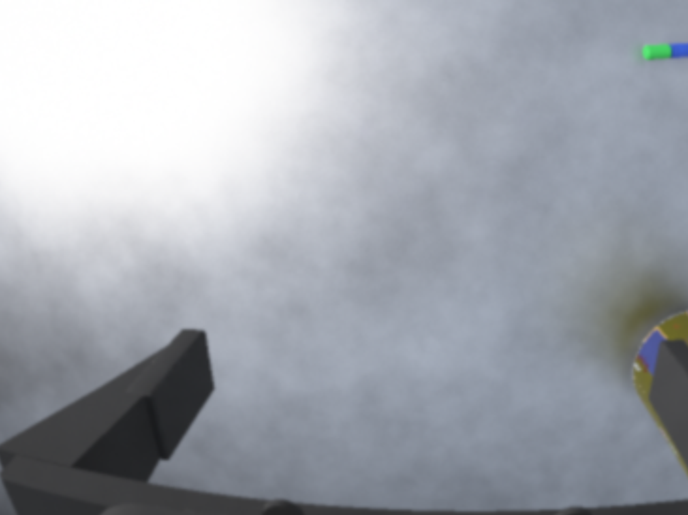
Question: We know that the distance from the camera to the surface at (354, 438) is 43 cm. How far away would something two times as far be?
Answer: That comes to 86 cm.

